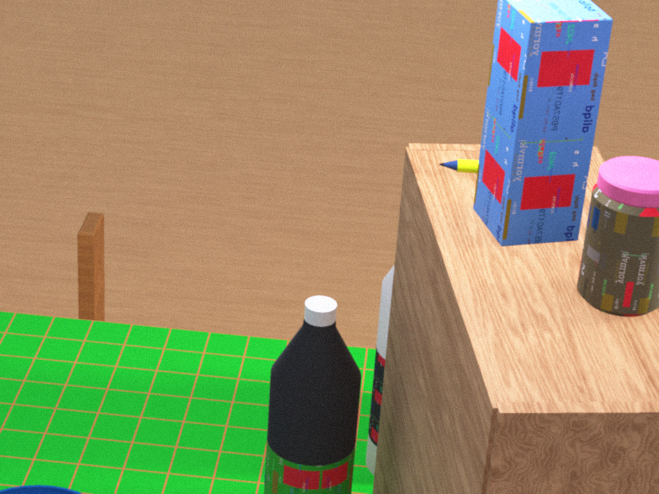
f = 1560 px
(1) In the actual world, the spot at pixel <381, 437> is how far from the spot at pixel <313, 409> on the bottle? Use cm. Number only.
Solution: 16.9
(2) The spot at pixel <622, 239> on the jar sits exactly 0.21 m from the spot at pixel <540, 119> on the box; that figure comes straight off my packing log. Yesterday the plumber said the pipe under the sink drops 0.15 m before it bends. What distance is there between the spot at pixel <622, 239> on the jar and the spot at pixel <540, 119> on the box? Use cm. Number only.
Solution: 21
